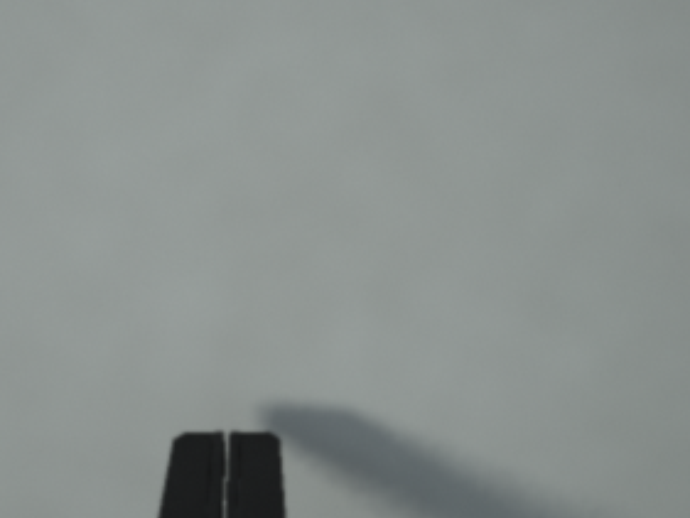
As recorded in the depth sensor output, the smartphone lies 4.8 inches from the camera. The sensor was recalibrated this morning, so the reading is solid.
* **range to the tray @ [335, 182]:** 4.6 inches.
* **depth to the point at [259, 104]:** 4.4 inches.
